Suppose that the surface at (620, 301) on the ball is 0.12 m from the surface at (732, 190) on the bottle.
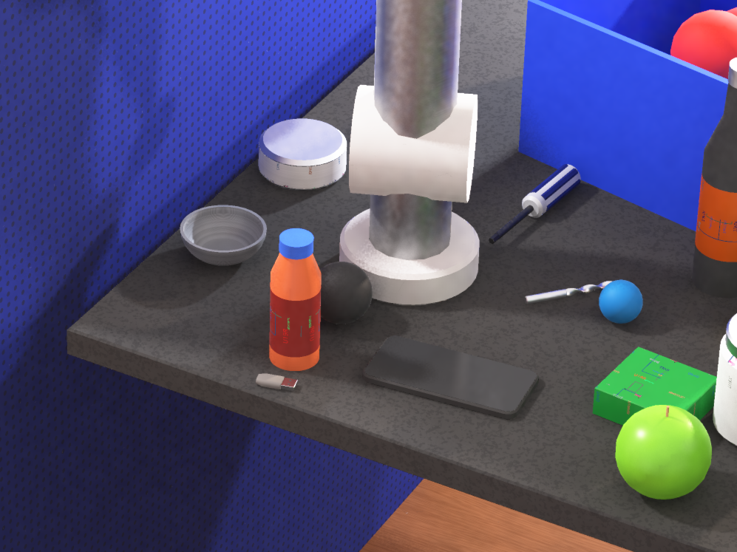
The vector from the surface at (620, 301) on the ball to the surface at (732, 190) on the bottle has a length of 0.12 m.
